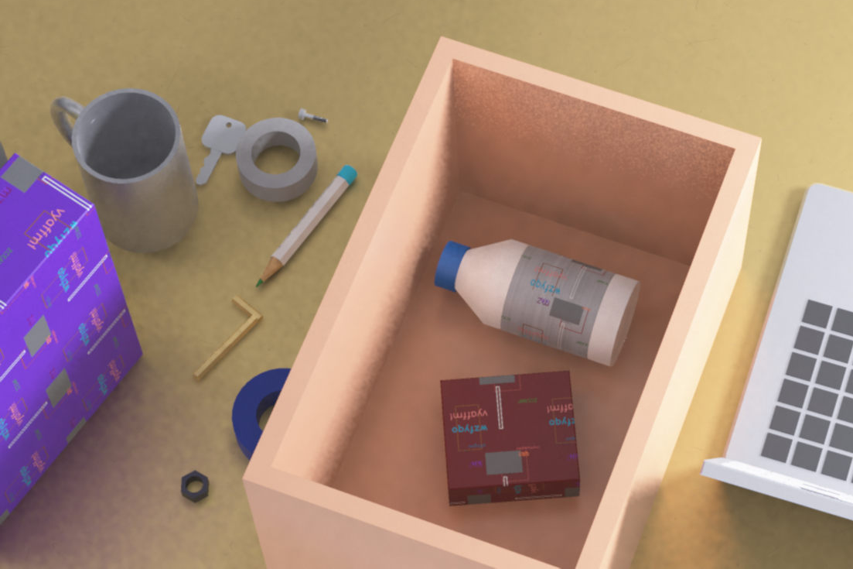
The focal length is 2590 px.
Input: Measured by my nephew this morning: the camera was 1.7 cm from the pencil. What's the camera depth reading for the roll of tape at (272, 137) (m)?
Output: About 1.7 meters.
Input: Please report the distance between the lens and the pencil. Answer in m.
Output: 1.7 cm can't be right. It looks like about 1.7 meters.
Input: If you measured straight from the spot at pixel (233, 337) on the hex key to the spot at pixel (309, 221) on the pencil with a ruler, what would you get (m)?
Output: About 0.1 meters.
